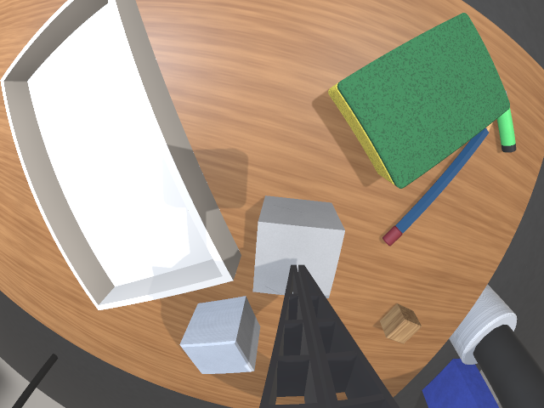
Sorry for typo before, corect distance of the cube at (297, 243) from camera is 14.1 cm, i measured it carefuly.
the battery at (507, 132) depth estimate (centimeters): 14.1
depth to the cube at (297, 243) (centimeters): 14.1
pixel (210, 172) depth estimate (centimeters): 18
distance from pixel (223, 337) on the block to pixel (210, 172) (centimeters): 12
